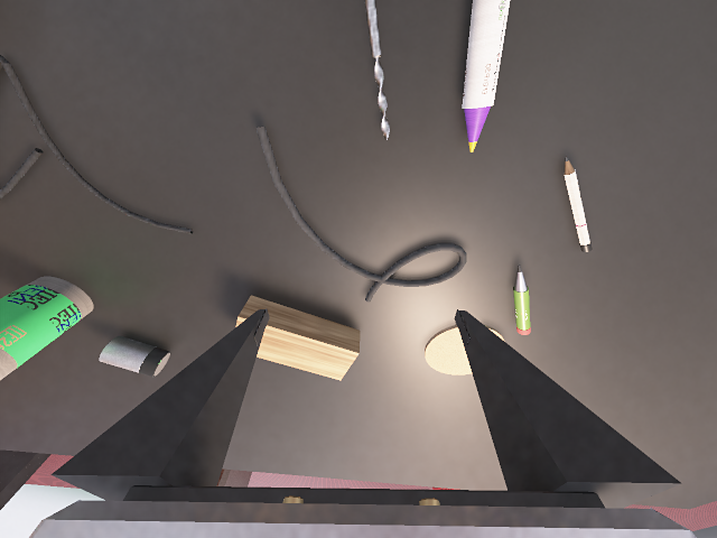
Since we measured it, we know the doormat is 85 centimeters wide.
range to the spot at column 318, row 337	26.2 centimeters.
